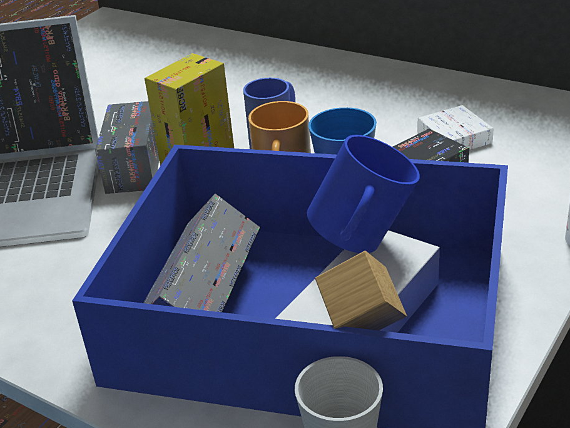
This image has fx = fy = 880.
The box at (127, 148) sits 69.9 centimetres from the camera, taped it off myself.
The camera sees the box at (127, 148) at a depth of 69.9 centimetres.
